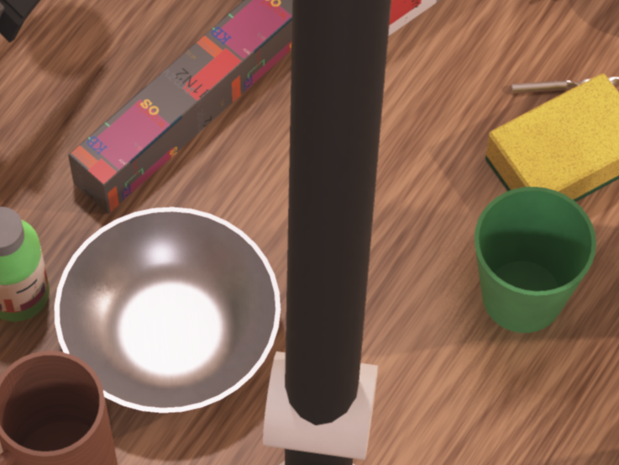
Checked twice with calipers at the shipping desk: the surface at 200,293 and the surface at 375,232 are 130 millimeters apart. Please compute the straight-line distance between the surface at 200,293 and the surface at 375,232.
130 millimeters

